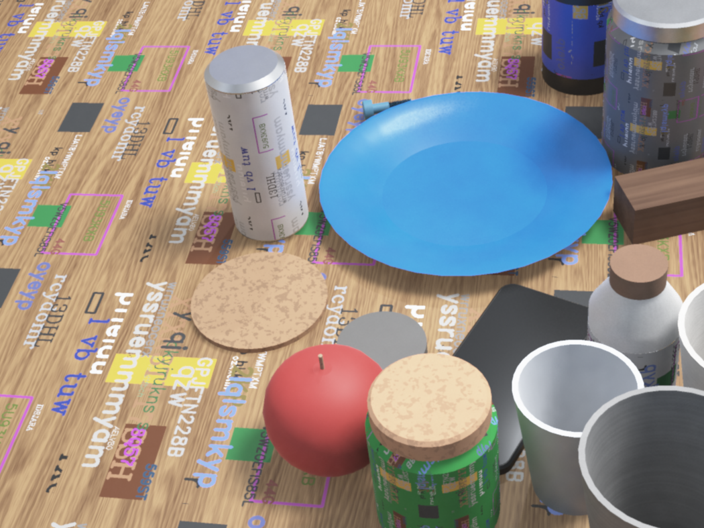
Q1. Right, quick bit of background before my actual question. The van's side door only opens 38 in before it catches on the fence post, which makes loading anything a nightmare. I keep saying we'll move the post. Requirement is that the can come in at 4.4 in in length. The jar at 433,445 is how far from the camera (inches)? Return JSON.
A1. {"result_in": 24.1}

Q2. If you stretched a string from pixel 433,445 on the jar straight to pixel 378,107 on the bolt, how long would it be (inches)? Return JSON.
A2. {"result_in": 16.3}

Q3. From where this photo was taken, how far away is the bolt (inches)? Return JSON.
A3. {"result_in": 38.1}

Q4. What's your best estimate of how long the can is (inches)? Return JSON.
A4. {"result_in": 5.5}

